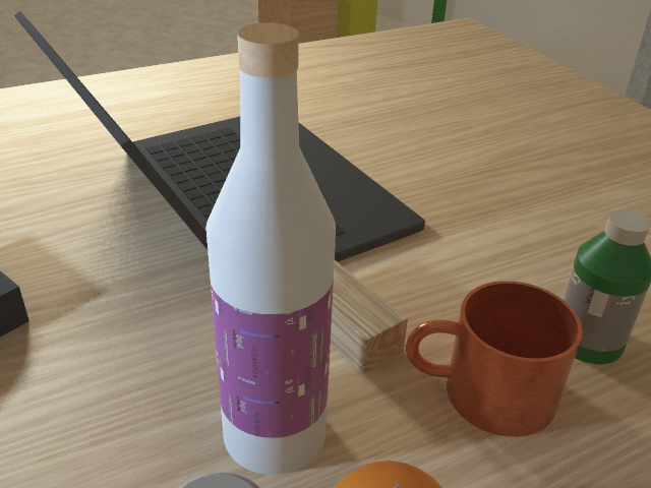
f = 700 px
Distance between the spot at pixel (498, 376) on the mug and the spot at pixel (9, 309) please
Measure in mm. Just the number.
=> 400
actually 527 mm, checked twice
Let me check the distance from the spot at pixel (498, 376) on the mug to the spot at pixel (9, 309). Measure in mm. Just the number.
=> 527
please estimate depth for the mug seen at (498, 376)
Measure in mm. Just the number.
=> 653
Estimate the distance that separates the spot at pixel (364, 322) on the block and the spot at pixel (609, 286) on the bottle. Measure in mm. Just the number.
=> 253
